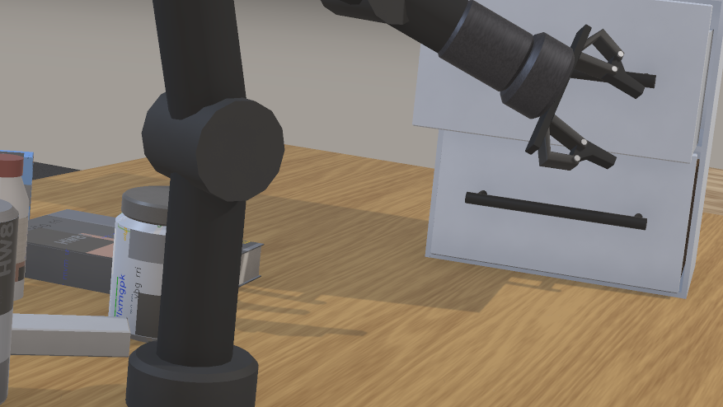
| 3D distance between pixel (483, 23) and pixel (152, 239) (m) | 0.29 |
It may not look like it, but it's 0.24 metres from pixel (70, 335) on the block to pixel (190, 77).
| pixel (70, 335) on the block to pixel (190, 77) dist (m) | 0.24 |
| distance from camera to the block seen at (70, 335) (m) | 0.94 |
